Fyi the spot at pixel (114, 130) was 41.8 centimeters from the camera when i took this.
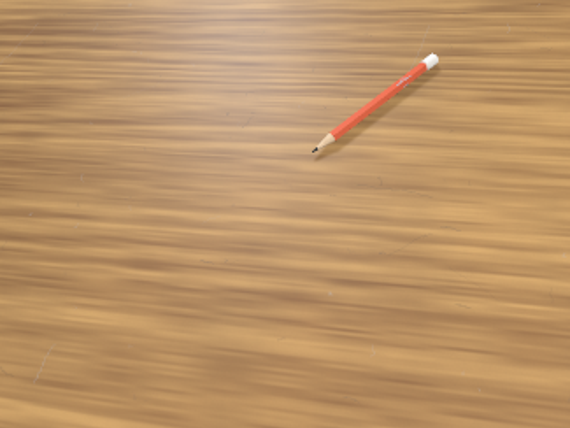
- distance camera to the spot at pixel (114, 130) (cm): 41.8
